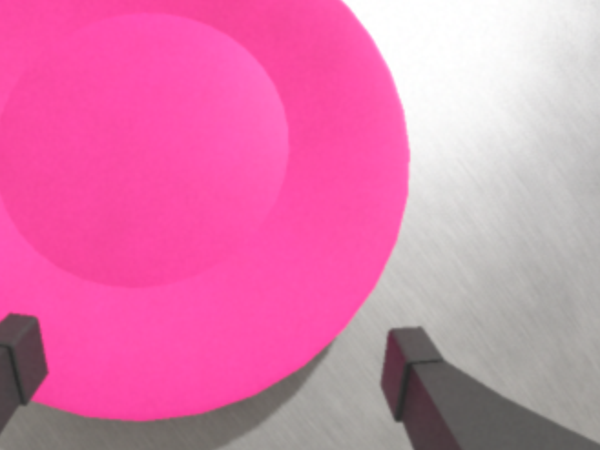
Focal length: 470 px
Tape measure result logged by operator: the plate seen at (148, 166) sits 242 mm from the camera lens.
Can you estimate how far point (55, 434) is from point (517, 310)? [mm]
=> 274 mm
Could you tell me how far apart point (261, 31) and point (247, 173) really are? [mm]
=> 94 mm
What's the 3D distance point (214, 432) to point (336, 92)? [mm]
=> 199 mm
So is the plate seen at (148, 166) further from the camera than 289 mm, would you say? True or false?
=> false
